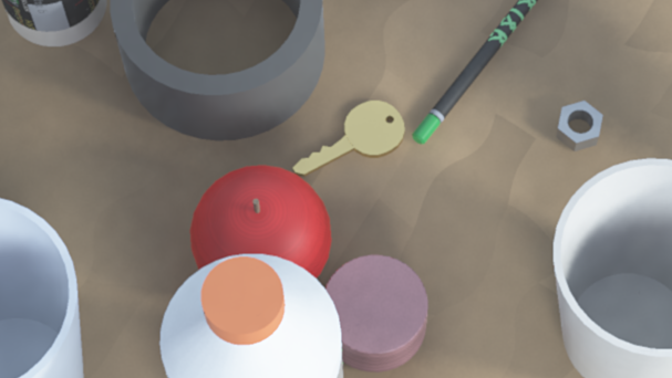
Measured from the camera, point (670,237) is 31 inches away.
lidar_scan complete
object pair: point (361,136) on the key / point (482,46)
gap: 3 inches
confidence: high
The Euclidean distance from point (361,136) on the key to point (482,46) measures 3 inches.
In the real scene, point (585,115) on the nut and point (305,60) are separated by 6 inches, point to point.
